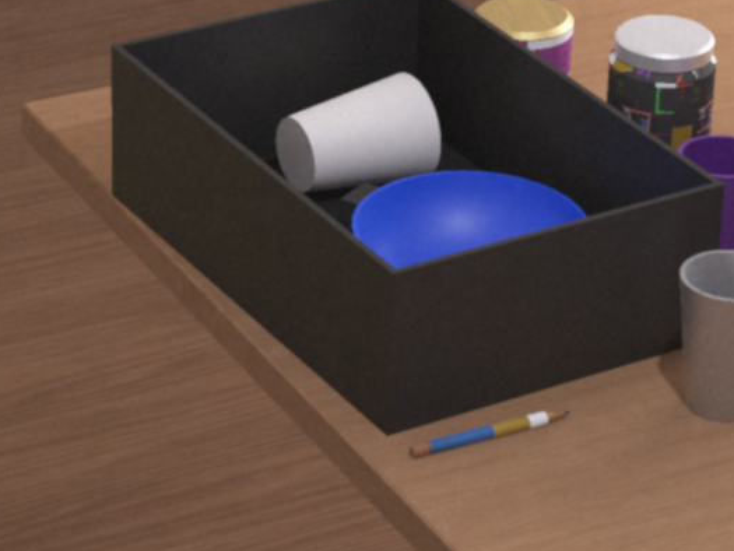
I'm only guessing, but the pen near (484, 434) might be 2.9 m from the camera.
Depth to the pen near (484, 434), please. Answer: 2.32 m.
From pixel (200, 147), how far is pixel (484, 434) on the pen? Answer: 0.3 m.
